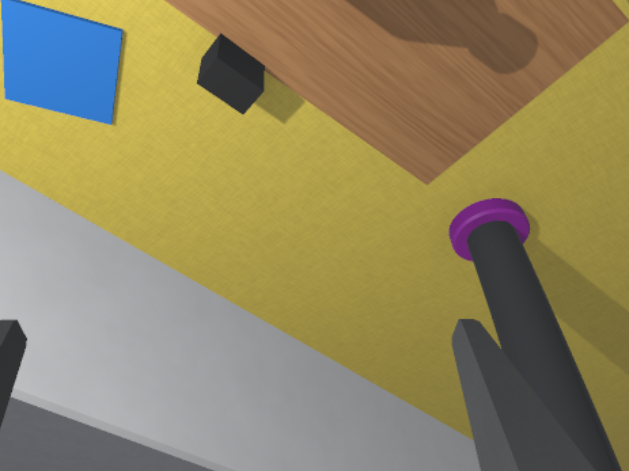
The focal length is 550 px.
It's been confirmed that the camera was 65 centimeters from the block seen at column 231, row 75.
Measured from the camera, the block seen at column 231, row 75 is 65 centimeters away.
